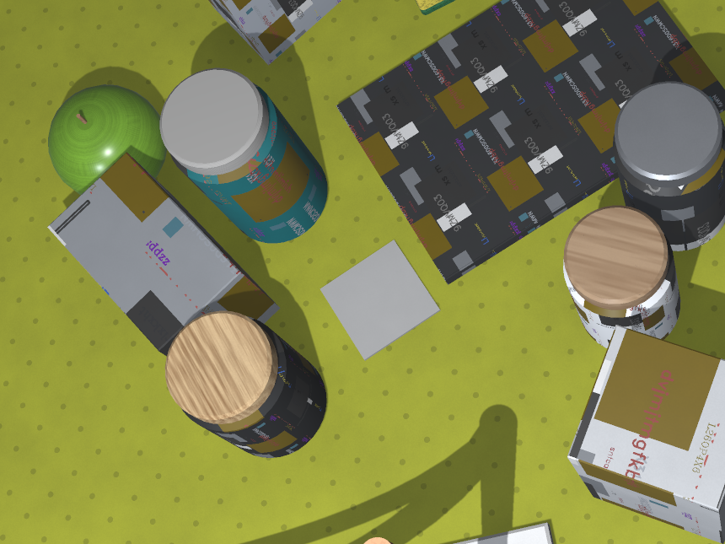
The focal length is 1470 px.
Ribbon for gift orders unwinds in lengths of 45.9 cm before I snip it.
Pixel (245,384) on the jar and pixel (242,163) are 12.5 cm apart.
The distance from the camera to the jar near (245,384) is 80.4 cm.
